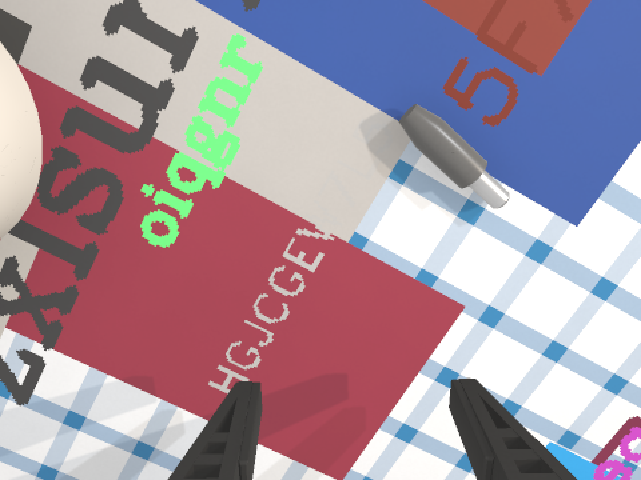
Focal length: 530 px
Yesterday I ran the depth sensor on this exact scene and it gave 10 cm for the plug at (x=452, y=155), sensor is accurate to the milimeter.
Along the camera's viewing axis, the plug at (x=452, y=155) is 10 cm out.
